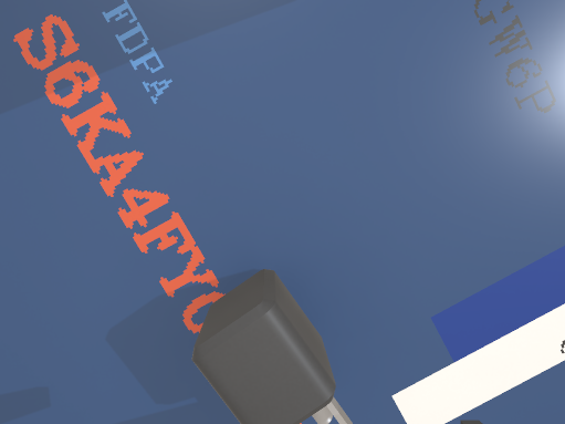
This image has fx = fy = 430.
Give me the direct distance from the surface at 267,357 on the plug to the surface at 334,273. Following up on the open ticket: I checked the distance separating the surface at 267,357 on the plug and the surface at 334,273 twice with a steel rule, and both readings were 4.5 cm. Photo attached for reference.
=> 4.5 cm
